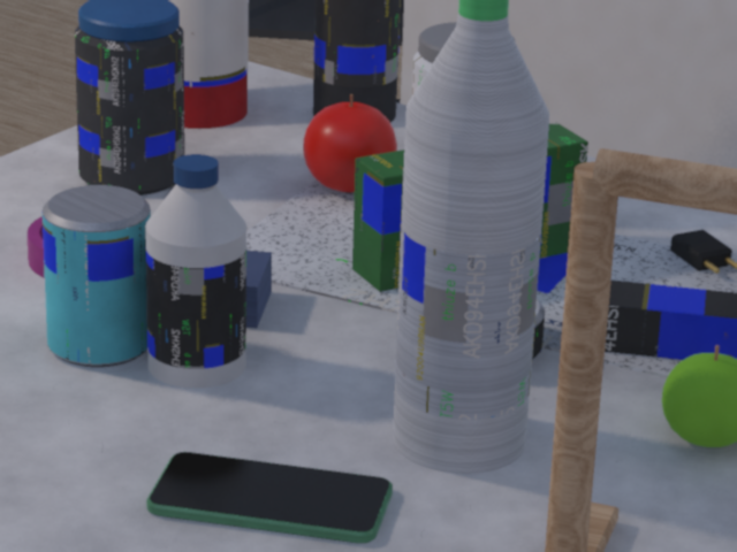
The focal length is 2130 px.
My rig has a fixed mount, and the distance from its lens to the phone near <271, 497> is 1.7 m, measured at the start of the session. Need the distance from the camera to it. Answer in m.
1.7
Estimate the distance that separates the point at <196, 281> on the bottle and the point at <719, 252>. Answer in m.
0.6
